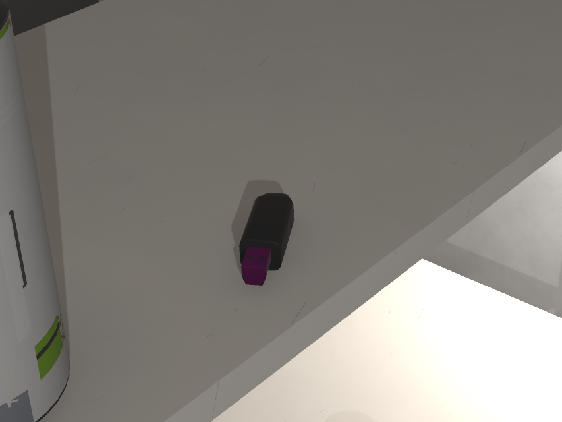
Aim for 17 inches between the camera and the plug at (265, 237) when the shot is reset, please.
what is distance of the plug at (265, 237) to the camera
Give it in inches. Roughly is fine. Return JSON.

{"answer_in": 15}

